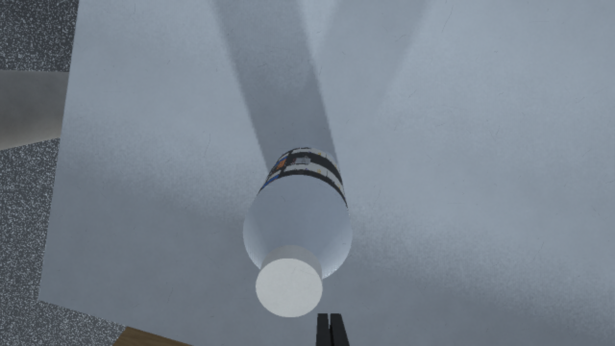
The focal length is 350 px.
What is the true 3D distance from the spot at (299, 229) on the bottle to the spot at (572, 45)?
291 millimeters
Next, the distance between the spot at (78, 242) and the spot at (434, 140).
369 millimeters
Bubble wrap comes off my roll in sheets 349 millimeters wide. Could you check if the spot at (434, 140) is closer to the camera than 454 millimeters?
yes
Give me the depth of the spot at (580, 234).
341 millimeters
